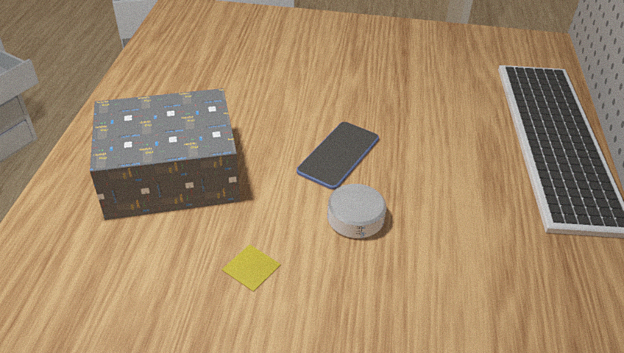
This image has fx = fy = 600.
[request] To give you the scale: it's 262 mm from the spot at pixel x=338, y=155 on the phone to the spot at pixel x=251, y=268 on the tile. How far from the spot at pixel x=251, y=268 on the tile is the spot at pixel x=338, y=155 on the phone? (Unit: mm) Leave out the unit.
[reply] 262
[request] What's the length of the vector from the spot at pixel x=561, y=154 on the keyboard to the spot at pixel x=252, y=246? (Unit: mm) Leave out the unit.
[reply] 534
